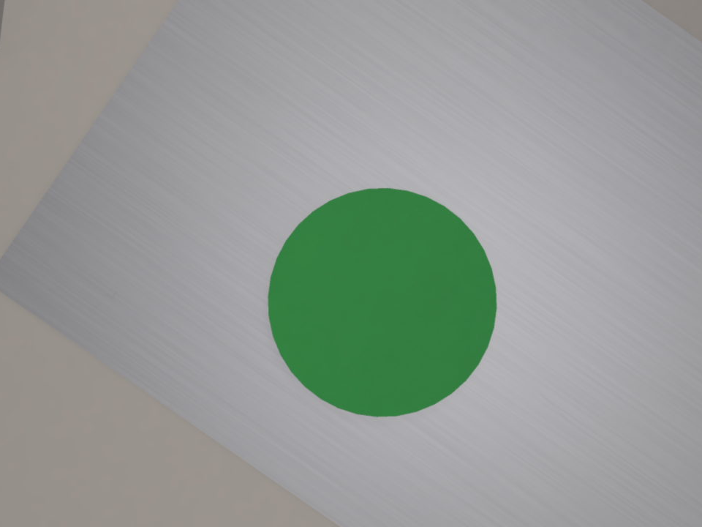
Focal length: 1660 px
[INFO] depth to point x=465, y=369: 655 mm.
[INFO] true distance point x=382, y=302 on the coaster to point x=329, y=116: 76 mm.
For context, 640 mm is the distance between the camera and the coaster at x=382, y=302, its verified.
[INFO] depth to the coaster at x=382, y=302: 640 mm.
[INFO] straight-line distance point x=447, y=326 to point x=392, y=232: 42 mm.
